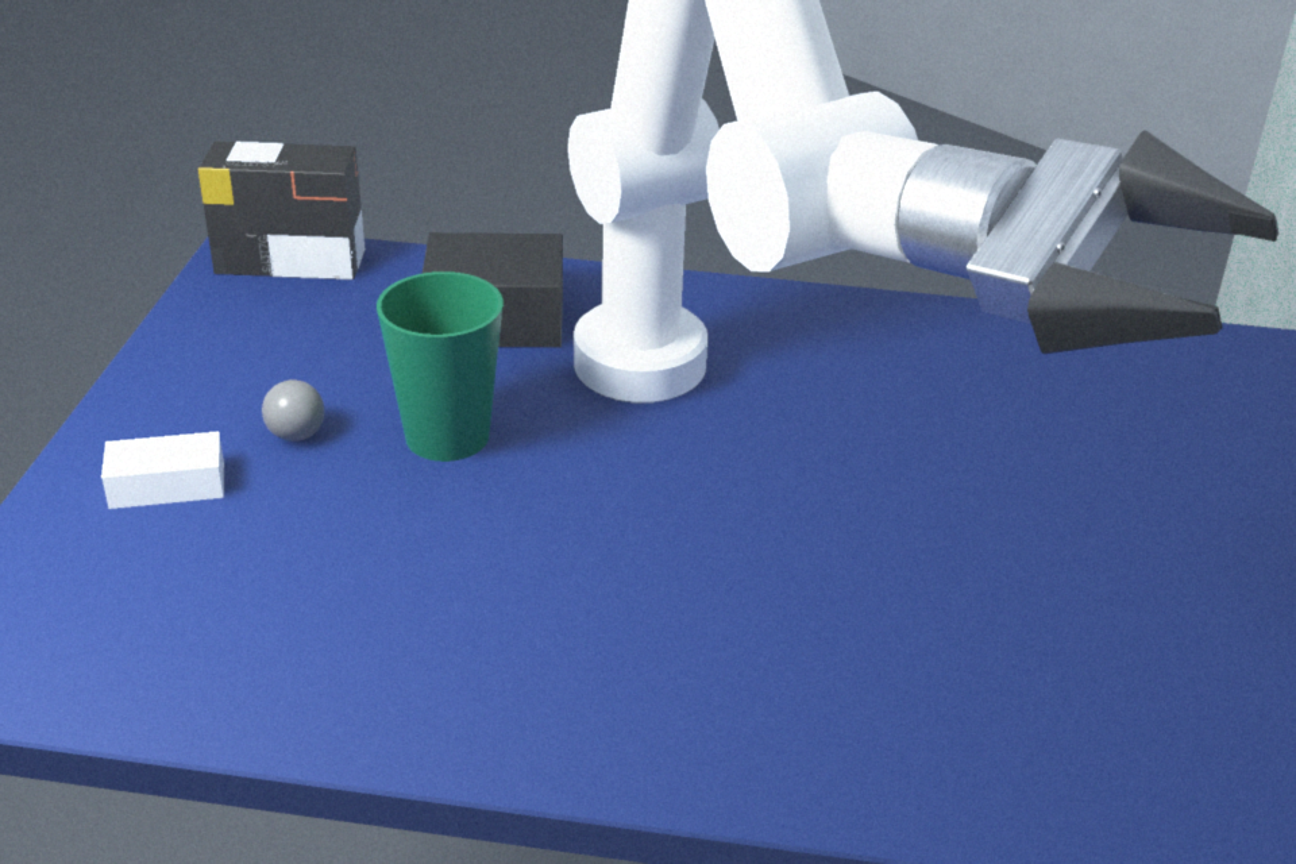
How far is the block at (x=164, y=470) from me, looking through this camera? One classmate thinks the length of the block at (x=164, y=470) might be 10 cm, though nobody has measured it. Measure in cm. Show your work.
True size: about 7.7 cm
Edge pixels: (102, 475), (223, 464)
Size in pixels = sqrt((223 - 102)^2 + (475 - 464)^2) = 121 px
Focal length: about 1610 px
Distance = focal length * true size / size in pixels = 1610 * 7.7 / 121 = 102.5 cm
